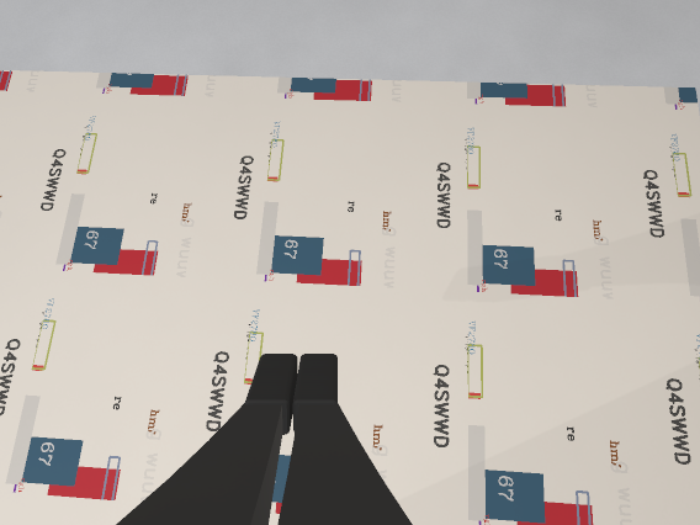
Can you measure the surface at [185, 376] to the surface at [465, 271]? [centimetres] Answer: 10
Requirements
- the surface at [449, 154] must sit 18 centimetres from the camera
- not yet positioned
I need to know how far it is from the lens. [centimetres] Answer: 19
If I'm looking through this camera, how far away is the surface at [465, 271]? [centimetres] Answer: 17
